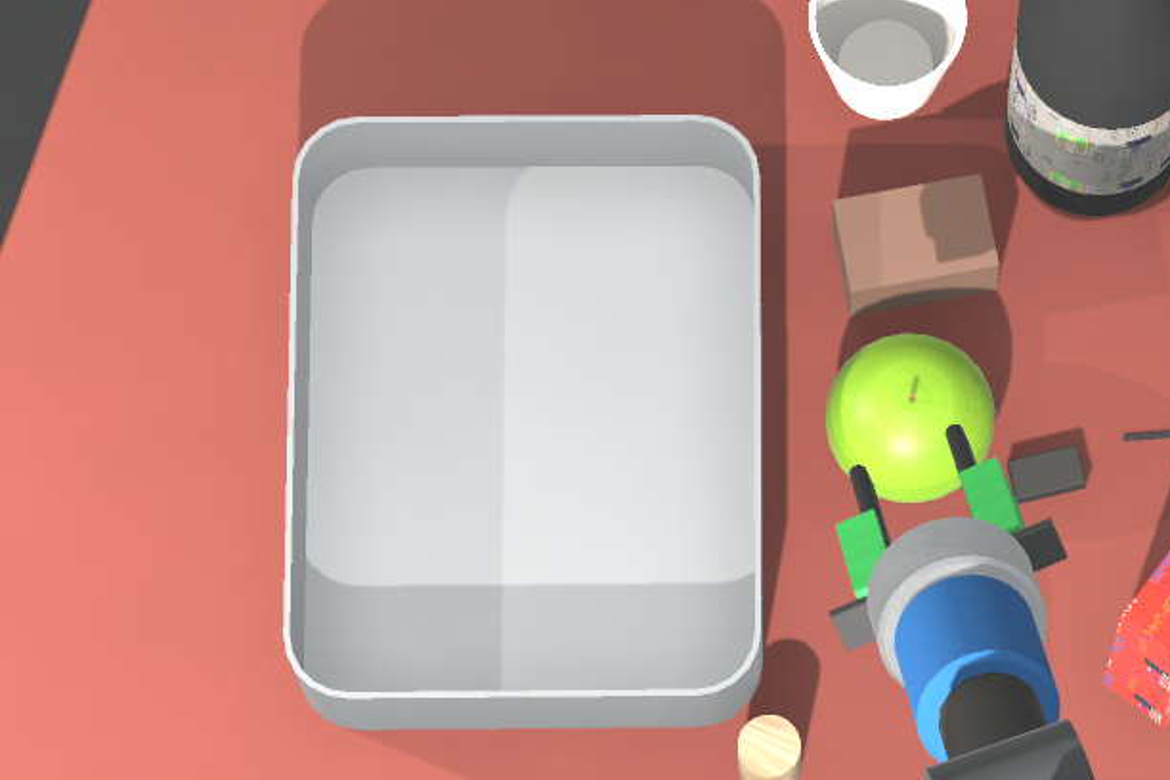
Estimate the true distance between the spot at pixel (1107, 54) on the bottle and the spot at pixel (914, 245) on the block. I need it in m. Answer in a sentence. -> The spot at pixel (1107, 54) on the bottle and the spot at pixel (914, 245) on the block are 0.22m apart.
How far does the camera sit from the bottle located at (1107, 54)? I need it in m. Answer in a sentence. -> The distance from the camera to the bottle located at (1107, 54) is 2.65m.
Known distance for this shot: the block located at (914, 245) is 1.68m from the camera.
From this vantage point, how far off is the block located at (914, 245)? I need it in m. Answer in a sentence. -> The camera is separated from the block located at (914, 245) by 1.68m.
